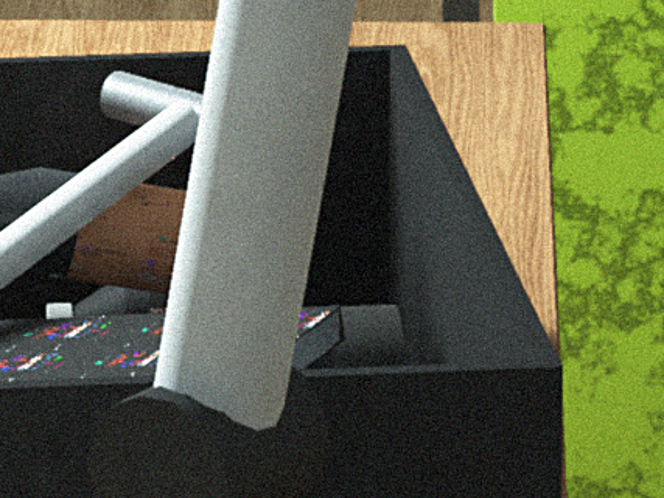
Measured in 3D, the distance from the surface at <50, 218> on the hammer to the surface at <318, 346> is 0.7 feet.
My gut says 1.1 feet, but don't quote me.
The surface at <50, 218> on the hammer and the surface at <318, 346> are 0.7 feet apart.
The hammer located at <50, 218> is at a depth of 12.5 feet.
